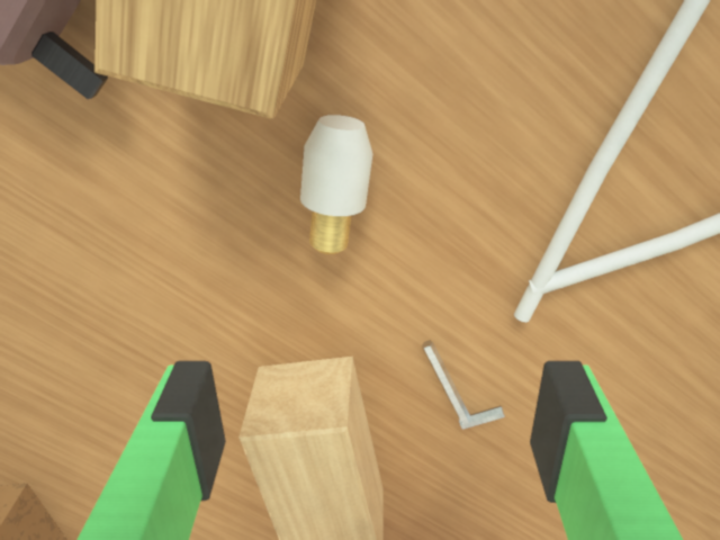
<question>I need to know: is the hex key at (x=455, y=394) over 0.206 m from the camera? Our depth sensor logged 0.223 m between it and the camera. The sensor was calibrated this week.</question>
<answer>yes</answer>
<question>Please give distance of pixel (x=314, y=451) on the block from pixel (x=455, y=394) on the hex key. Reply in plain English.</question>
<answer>Straight line: 0.06 m.</answer>
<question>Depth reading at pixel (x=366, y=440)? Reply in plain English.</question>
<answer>The depth is 0.226 m.</answer>
